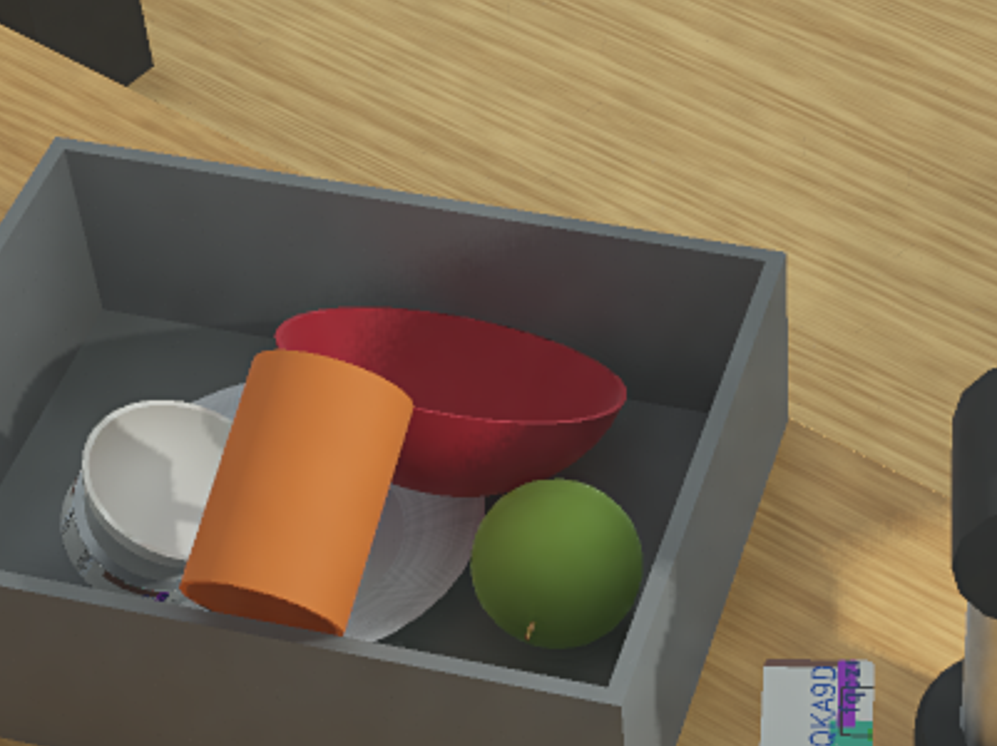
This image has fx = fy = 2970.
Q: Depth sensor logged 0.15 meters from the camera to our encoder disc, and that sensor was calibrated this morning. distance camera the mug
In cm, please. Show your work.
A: Actual size ≈ 7.4 cm
Edges: (220, 469), (380, 517)
Size in pixels = √((380 - 220)² + (517 - 469)²) = 167 px
Depth = focal length · actual size / size in pixels = 2970 · 7.4 / 167 = 131.6 cm
